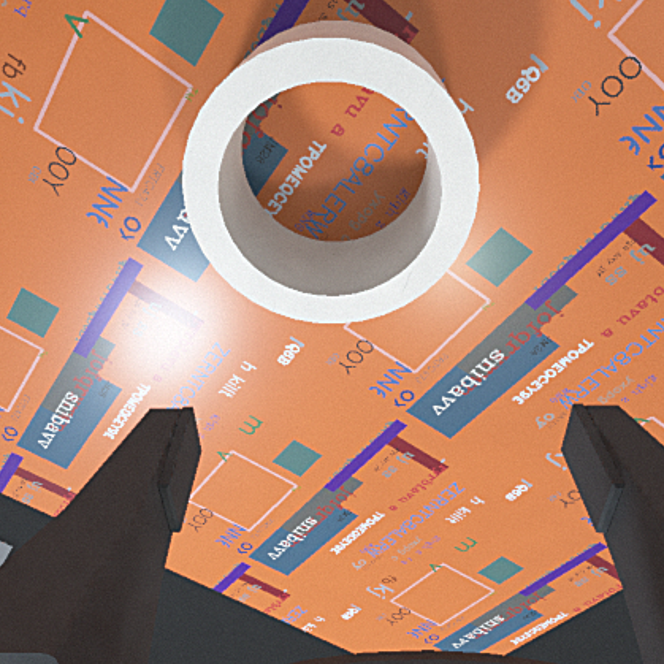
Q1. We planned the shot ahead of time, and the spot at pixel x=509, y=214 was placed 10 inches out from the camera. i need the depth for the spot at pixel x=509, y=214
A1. 10 inches

